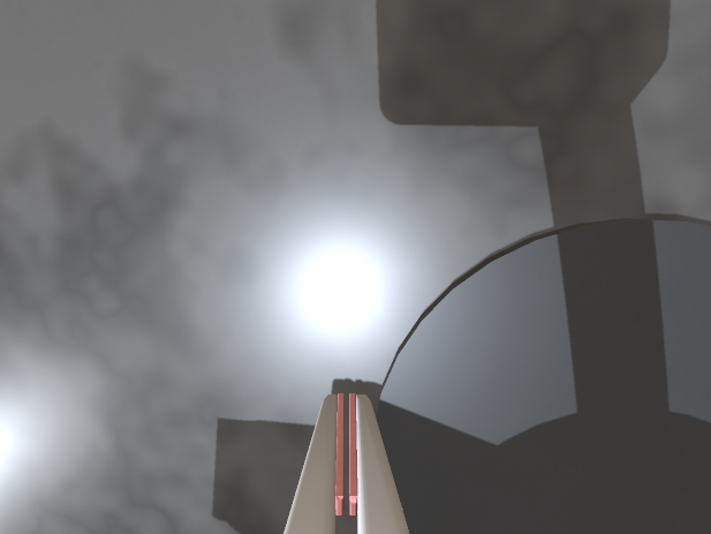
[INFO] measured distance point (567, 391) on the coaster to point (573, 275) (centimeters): 2.1
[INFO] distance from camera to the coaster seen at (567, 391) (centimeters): 8.1
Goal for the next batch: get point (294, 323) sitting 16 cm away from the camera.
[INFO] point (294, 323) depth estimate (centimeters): 8.9
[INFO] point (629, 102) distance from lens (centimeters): 7.5
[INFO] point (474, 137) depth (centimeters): 7.9
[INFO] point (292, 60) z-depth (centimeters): 8
